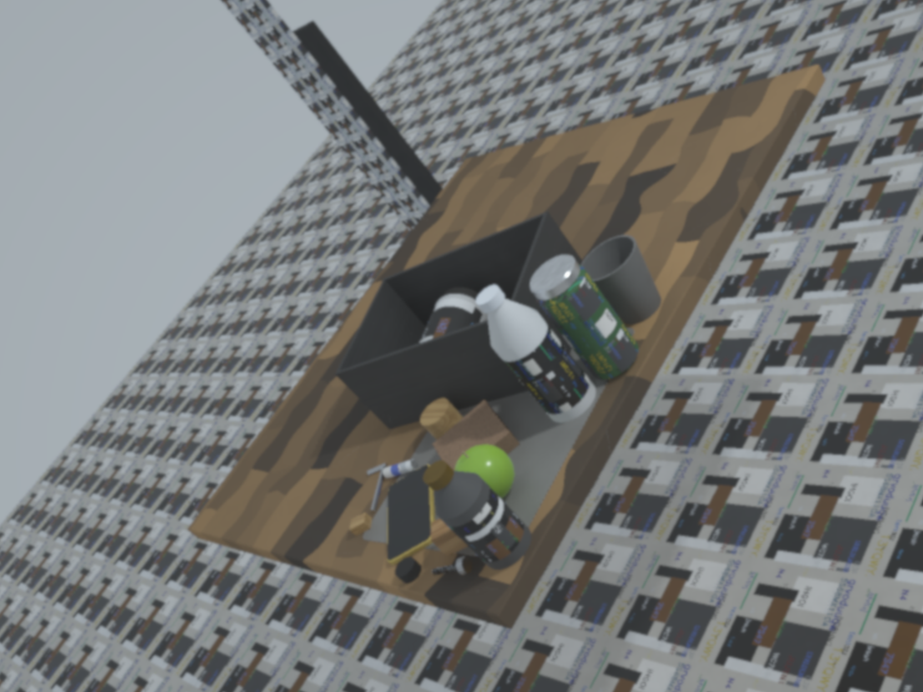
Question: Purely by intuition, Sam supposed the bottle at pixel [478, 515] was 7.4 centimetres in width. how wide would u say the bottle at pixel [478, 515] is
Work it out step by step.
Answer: Depth ≈ 100.2 cm
Opposite edges: (454, 533), (494, 493)
Size in the image = √((494 - 454)² + (533 - 493)²) = 57 px
Focal length ≈ 960 px
Physical size = depth · size in the image / focal length = 100.2 · 57 / 960 = 5.9 cm
